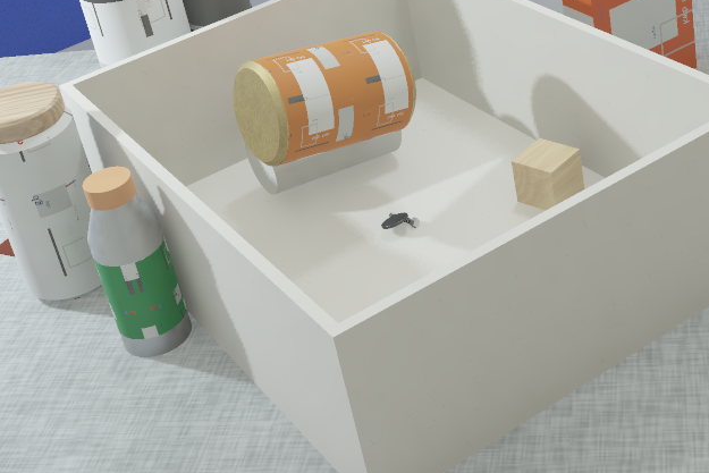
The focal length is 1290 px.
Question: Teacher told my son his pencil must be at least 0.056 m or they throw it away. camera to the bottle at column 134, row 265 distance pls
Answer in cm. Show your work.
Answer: Physical span ≈ 4.4 cm
Edges: (99, 272), (168, 249)
Span in the image = sqrt((168 - 99)^2 + (272 - 249)^2) = 73 px
Depth = focal length * physical span / span in the image = 1290 * 4.4 / 73 = 77.8 cm
